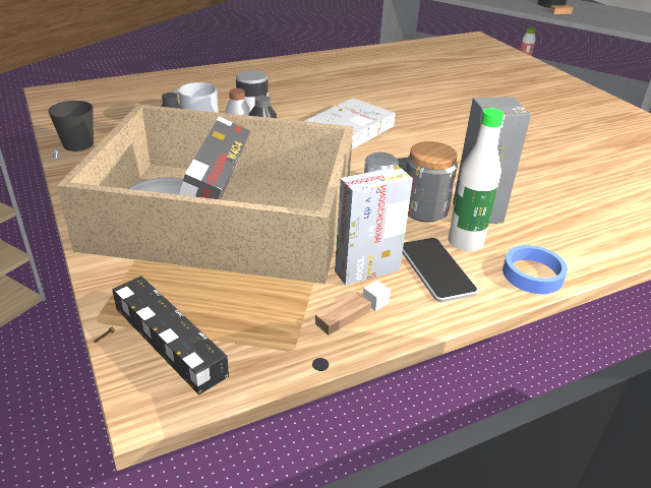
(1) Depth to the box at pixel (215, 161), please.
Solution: 93.6cm
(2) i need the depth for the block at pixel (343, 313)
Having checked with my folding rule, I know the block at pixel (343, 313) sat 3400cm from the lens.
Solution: That 3400cm doesn't fit this picture. I'd estimate 85.2cm.
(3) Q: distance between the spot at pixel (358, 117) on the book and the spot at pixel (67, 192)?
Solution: 65.7cm
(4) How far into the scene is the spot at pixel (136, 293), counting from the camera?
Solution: 83.6cm
